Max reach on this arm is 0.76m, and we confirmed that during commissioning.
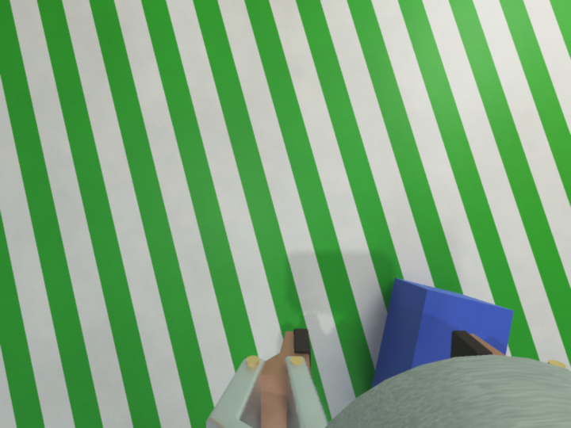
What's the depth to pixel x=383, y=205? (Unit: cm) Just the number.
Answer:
19.9
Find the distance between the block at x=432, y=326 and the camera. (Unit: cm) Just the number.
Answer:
15.1
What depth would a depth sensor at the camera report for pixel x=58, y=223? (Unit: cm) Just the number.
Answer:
19.6
